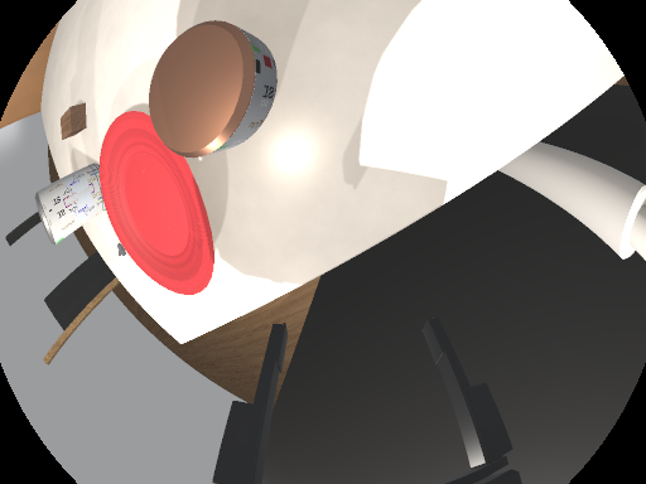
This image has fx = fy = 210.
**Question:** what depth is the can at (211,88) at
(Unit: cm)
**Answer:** roughly 7.8cm

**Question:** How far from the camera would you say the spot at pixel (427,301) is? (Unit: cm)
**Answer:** roughly 43.9cm

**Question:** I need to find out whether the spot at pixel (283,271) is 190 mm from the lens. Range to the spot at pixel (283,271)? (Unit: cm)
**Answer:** roughly 17.6cm

